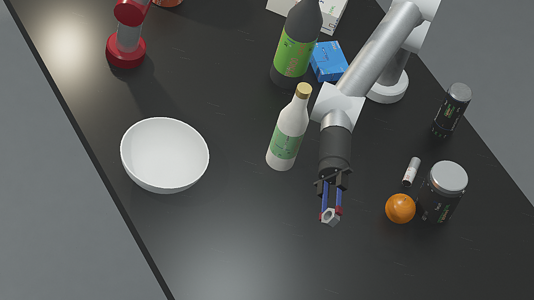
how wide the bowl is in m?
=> 0.18 meters
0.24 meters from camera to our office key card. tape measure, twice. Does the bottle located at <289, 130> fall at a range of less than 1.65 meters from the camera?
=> no
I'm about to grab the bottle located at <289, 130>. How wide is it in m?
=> 0.06 meters
